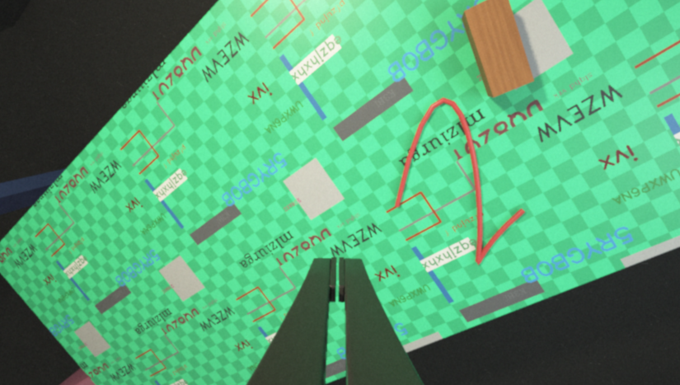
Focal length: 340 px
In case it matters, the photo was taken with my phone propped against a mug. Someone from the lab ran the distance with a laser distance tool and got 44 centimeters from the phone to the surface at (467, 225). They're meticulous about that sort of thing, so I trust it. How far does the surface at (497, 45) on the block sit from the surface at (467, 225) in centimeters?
I get 21.3 centimeters.
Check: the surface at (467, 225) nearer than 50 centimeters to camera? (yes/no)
yes
